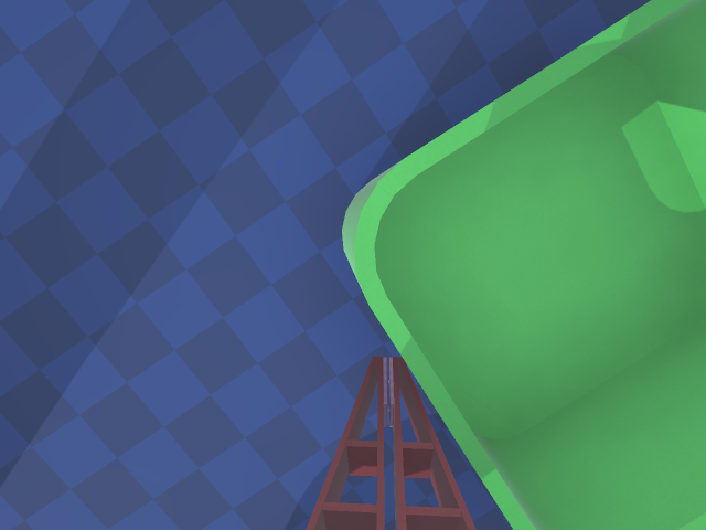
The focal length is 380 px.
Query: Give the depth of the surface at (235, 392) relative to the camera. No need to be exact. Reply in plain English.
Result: Close to 6 inches.
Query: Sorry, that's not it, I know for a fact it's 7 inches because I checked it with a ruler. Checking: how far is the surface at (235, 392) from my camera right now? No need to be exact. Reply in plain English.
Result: Depth: 7 inches.
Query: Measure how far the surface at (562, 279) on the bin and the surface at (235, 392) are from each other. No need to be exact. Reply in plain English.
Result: Straight line: 6 inches.
